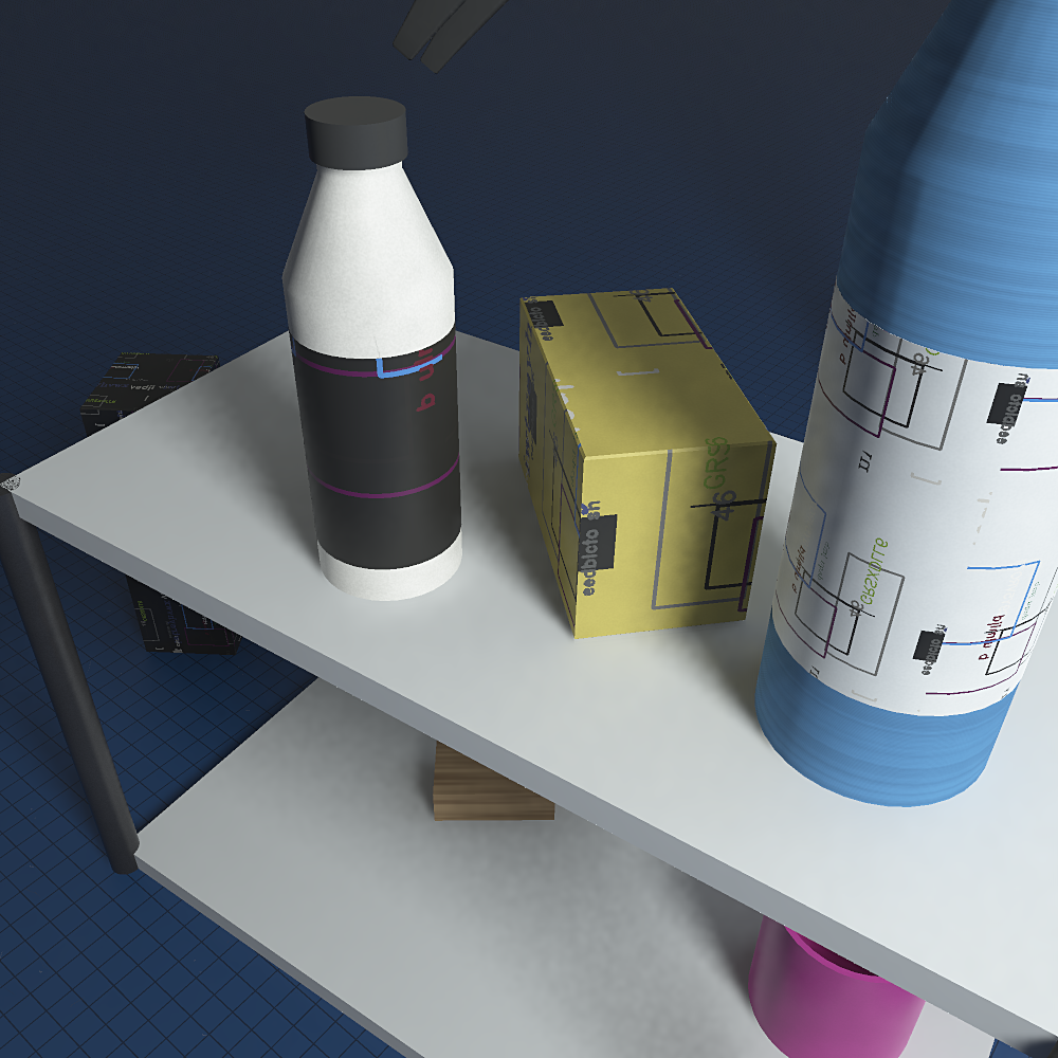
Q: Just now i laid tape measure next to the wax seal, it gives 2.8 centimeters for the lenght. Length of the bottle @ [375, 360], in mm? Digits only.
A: 173
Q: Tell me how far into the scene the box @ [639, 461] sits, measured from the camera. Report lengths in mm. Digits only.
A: 342
